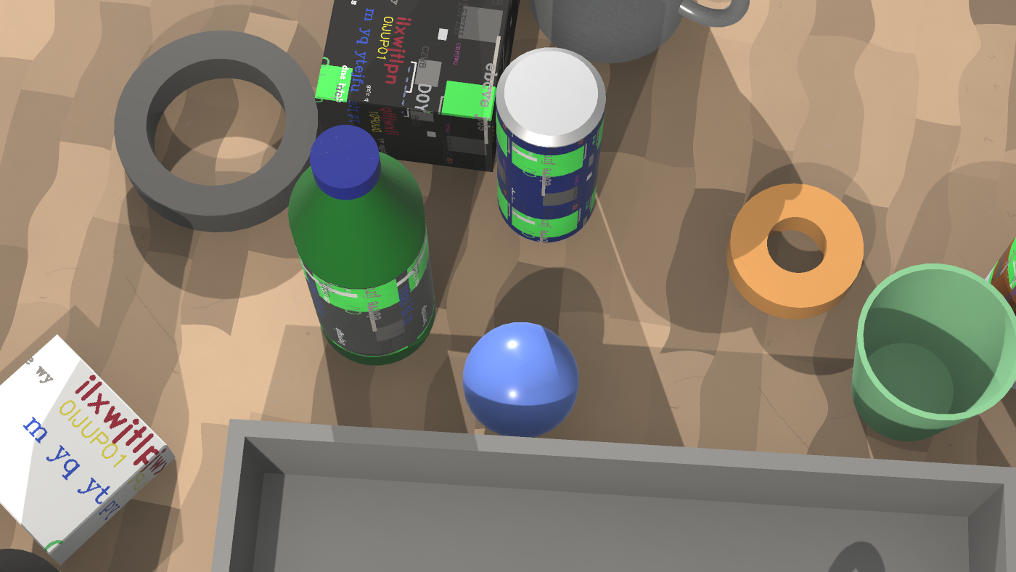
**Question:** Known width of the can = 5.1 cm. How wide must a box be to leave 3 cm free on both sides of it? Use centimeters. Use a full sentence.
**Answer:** That would be 11.1 cm.

